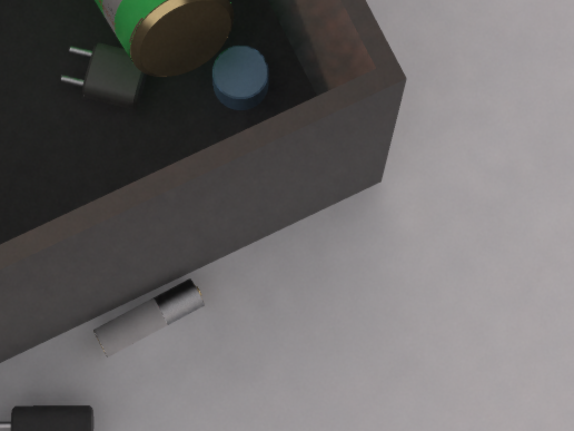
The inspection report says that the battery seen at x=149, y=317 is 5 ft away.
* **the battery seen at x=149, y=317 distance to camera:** 5 ft
